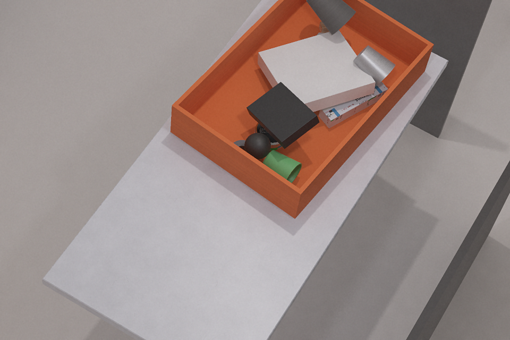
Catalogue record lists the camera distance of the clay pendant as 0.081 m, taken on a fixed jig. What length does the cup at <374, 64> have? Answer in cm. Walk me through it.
Depth ~ 326.3 cm
Edges: (361, 51), (386, 76)
Span in pixels = sqrt((386 - 361)**2 + (76 - 51)**2) = 35 px
Focal length ~ 1260 px
Physical span = depth * span in pixels / focal length = 326.3 * 35 / 1260 = 9.1 cm
